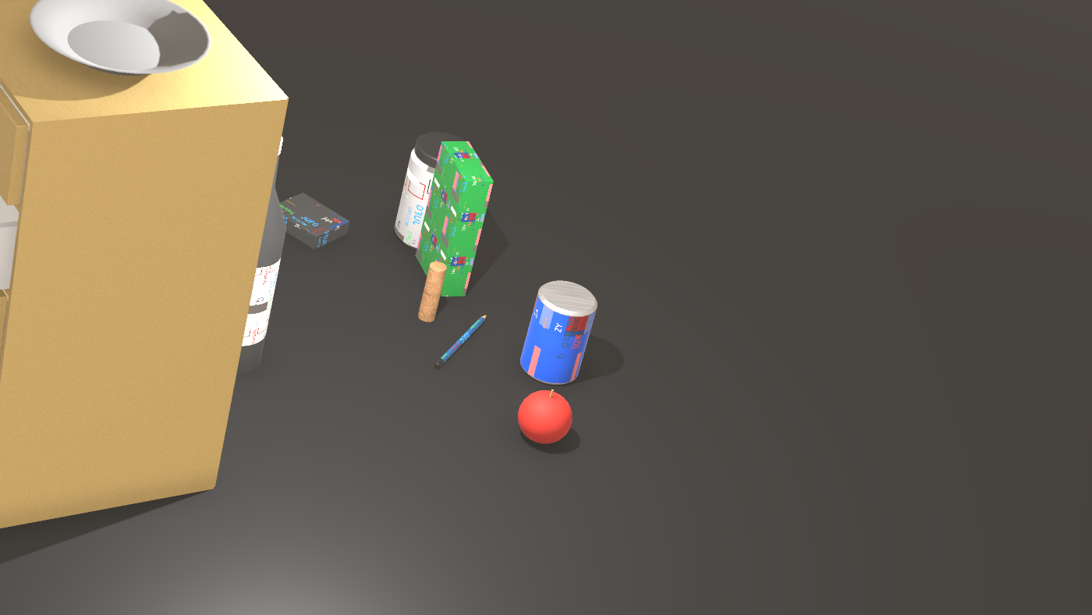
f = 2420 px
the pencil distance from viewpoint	3 meters.
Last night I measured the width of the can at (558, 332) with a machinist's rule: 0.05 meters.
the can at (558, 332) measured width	0.05 meters.
